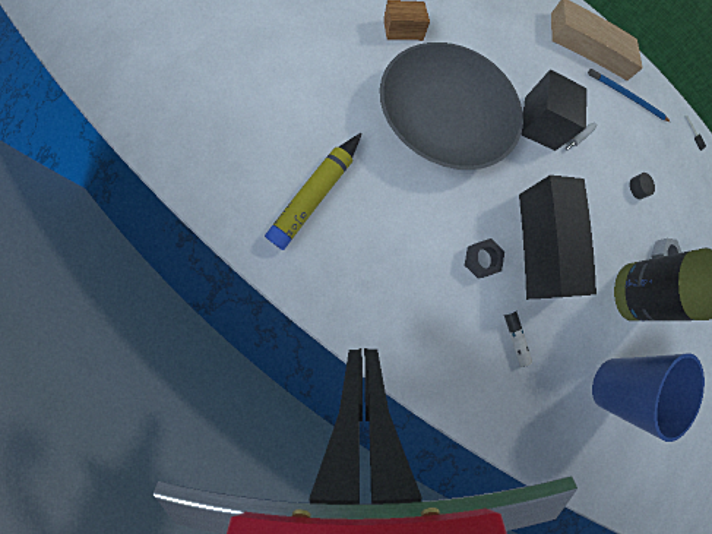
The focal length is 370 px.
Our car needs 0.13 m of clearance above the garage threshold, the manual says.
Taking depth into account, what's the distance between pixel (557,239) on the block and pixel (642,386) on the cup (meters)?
approximately 0.129 m
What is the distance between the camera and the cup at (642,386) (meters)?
approximately 0.196 m
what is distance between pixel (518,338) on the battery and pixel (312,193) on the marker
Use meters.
approximately 0.184 m
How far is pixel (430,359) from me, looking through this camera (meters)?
approximately 0.257 m
